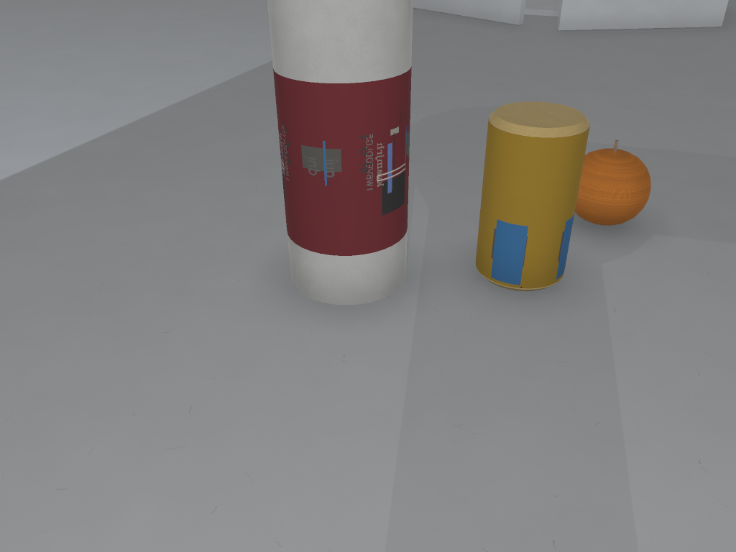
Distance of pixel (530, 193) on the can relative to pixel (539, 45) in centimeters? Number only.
87
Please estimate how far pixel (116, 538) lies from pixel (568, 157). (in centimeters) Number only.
33.4
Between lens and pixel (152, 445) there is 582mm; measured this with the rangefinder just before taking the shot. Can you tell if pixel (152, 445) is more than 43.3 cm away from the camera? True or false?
True
